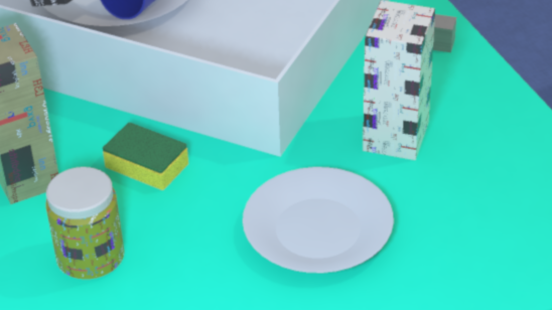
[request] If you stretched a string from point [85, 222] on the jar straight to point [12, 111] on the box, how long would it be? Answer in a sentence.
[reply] Measured in 3D, the distance from point [85, 222] on the jar to point [12, 111] on the box is 0.18m.
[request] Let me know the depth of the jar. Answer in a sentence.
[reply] The camera sees the jar at a depth of 1.46m.
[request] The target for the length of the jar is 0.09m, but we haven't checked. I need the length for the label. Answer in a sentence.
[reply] Along its longest axis, the jar measures 0.13m.
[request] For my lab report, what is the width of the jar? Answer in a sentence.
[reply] The physical width of the jar comes out to 0.08m.
